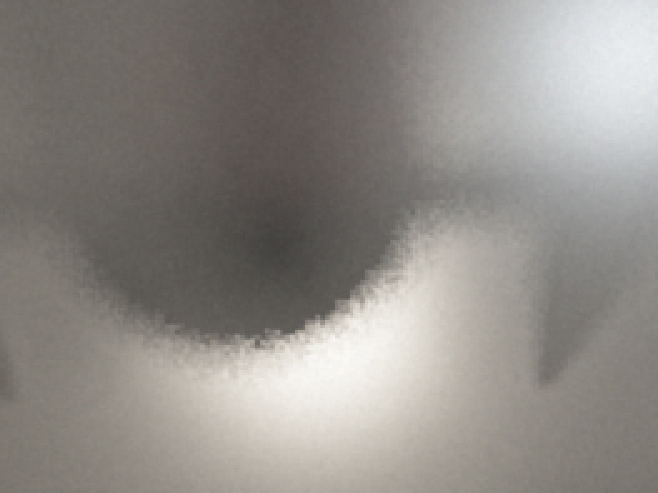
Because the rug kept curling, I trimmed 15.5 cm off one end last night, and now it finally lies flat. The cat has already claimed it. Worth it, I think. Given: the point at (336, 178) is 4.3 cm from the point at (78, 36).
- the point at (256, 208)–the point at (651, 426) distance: 7.8 cm
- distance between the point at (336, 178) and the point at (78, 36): 4.3 cm
